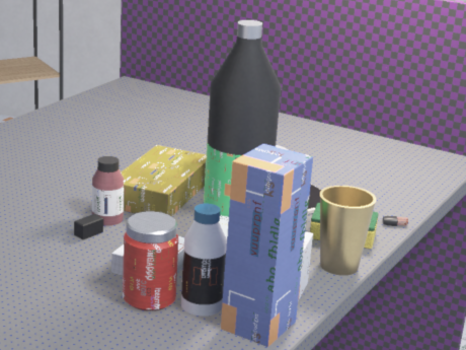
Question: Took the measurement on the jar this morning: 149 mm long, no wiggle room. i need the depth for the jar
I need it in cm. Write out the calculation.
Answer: Actual size ≈ 14.9 cm (as stated)
Endpoints: (149, 311), (152, 212)
Apparent size = √((152 − 149)² + (311 − 212)²) = 99 px
Focal length ≈ 950 px
Depth = focal length × actual size ÷ apparent size = 950 × 14.9 ÷ 99 = 143.0 cm
